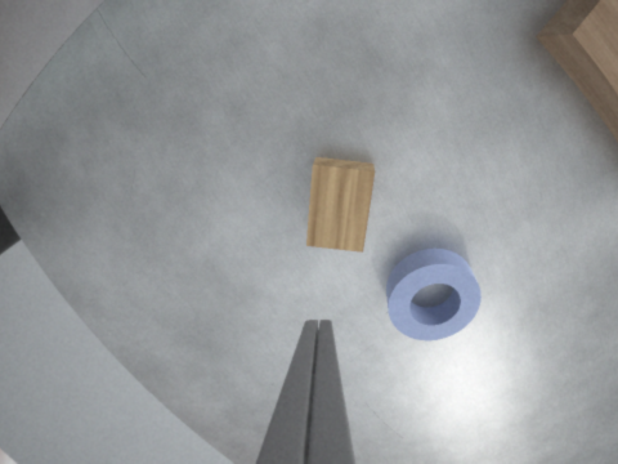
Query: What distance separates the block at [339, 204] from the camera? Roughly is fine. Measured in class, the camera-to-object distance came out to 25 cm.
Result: 25 cm.
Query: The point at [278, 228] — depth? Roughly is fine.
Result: Around 29 cm.
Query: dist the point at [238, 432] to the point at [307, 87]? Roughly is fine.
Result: Around 40 cm.
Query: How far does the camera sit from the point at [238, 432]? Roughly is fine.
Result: Around 42 cm.
